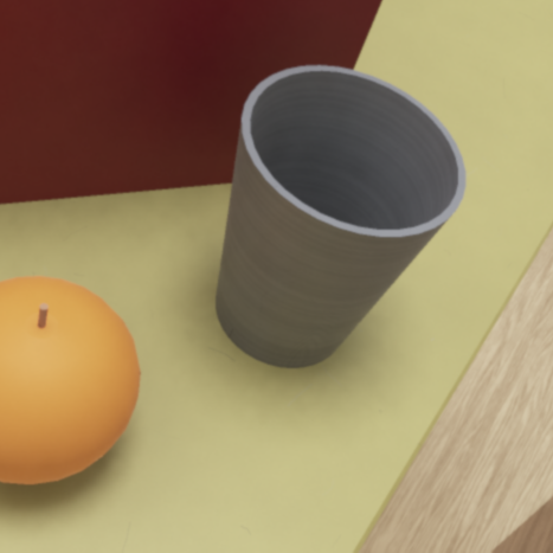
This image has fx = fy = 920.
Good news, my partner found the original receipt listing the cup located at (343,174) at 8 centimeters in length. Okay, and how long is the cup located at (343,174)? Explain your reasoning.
True span ≈ 8.0 cm, as given
Answer: 8.0 cm
